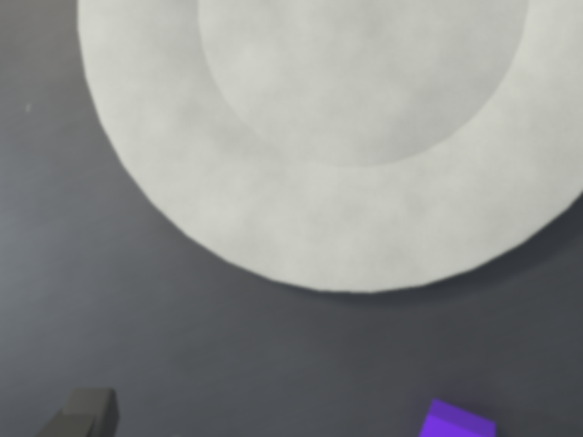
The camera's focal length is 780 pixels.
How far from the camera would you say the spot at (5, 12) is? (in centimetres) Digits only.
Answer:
39.3
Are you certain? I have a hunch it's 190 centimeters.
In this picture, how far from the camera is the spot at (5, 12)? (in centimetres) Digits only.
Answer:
39.3
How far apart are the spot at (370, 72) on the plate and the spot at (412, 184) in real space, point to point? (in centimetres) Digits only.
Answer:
5.2
